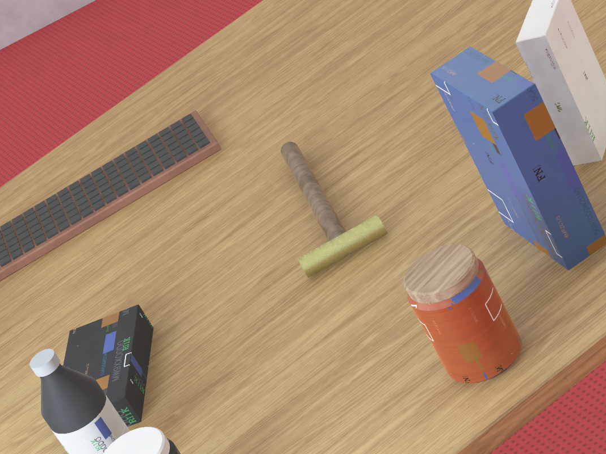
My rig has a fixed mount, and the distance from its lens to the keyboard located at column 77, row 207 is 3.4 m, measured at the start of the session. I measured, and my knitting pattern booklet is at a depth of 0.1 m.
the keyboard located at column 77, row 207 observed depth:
3.4 m
